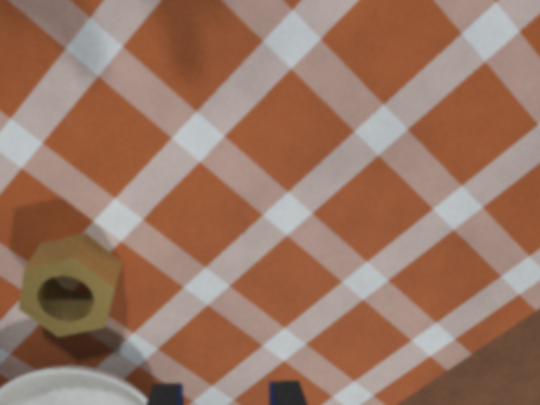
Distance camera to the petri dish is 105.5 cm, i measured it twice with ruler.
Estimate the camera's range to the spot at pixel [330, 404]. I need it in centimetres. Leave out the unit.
27.6

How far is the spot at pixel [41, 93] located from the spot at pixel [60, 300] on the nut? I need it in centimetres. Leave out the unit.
9.7

